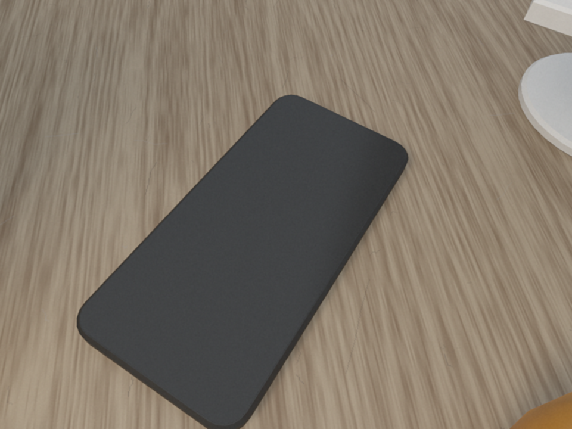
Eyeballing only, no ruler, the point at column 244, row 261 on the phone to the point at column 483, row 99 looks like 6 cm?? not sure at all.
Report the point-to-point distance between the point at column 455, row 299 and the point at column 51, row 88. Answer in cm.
23.3
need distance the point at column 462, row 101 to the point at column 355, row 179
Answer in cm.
9.8
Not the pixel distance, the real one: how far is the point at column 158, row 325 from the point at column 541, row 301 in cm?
16.1
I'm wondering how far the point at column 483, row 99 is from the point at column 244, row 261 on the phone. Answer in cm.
17.7
